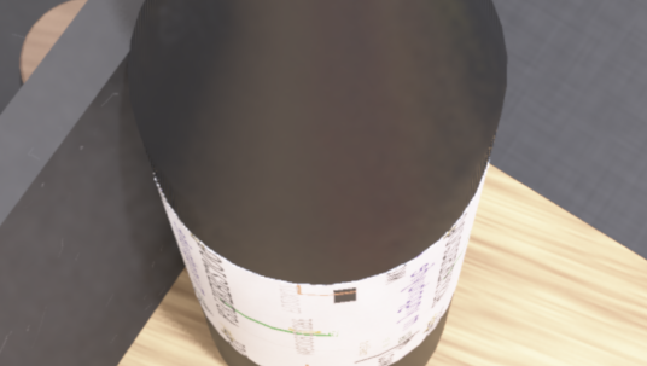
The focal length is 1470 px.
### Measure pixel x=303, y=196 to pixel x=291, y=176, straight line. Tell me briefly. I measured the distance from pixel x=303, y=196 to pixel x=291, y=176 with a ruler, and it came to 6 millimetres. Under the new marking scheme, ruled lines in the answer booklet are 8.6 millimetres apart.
Straight-line distance, pixel x=303, y=196 to pixel x=291, y=176: 6 millimetres.

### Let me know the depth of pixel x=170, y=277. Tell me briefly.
The scene depth at pixel x=170, y=277 is 464 millimetres.

